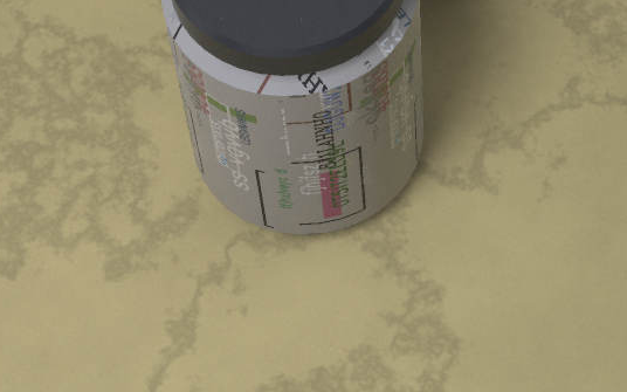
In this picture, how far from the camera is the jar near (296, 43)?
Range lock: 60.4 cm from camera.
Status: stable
60.4 cm
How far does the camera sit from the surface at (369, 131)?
64.7 cm
